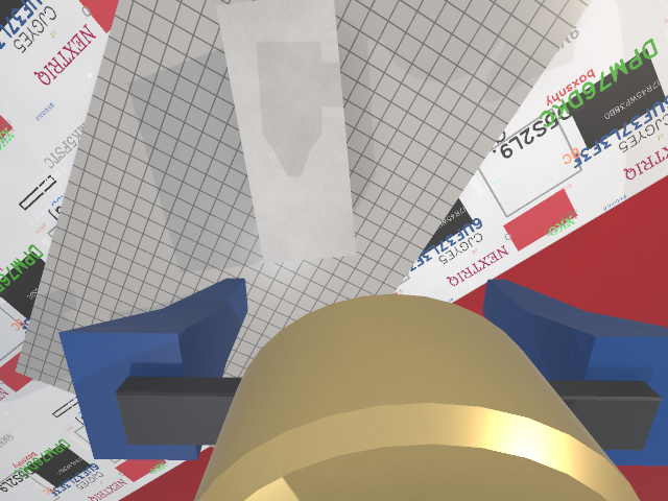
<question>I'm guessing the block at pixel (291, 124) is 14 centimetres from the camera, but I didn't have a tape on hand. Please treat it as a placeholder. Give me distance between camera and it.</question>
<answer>19 centimetres.</answer>
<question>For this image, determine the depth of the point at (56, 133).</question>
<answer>26.9 centimetres.</answer>
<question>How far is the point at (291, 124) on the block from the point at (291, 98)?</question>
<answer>1.3 centimetres.</answer>
